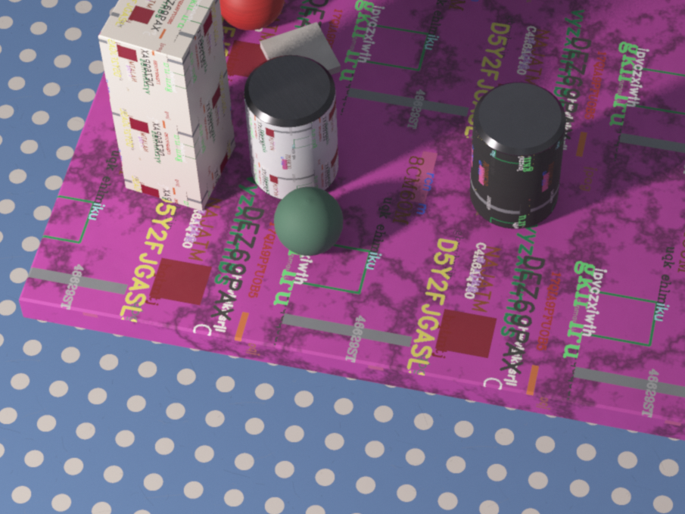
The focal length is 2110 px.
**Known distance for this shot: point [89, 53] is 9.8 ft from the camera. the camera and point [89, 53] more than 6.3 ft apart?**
yes

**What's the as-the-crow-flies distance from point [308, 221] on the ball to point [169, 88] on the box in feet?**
0.5

